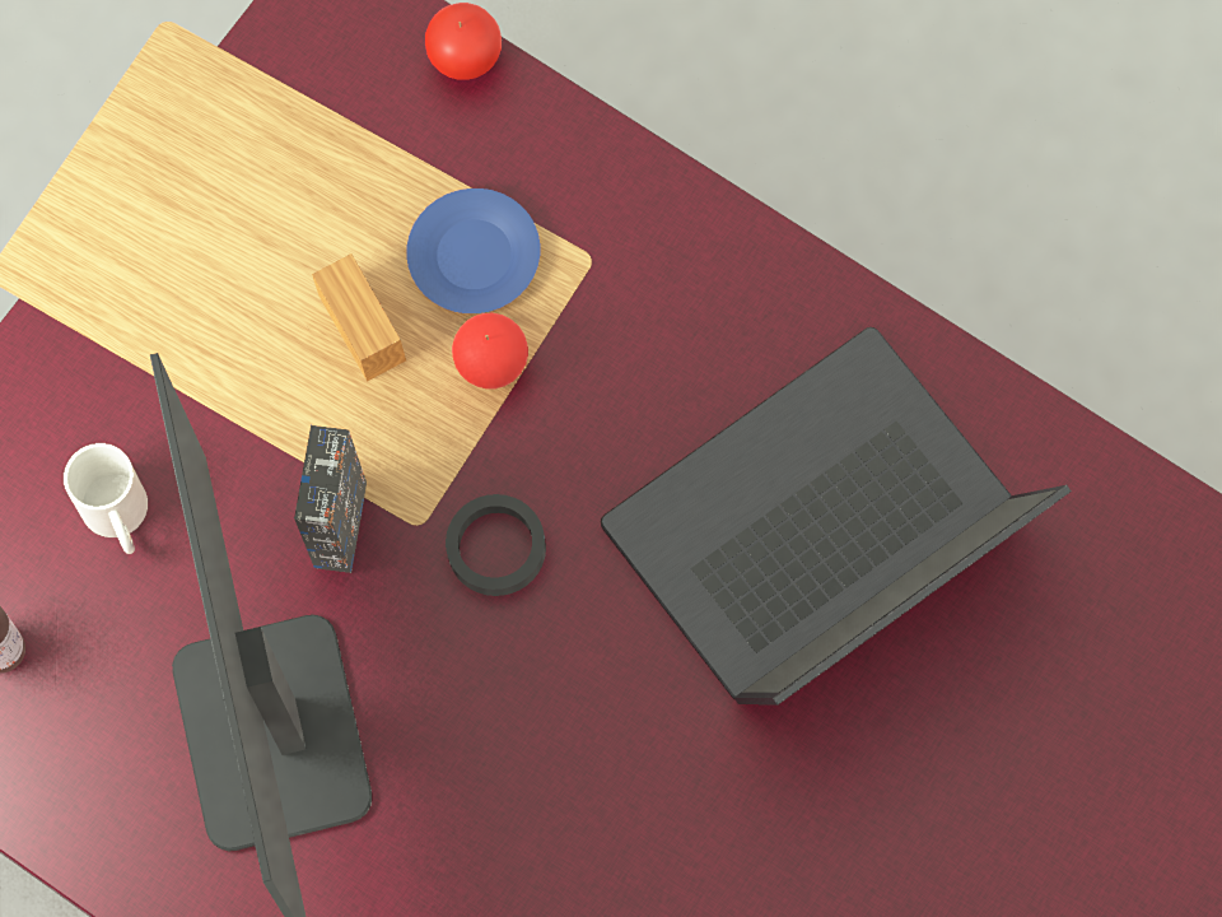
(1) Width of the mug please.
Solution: 0.07 m
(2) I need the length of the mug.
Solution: 0.1 m
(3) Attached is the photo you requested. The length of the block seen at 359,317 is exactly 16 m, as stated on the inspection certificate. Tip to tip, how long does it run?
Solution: I think there's been a mix-up: it looks like 0.12 m, not 16 m.
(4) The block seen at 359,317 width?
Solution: 0.05 m
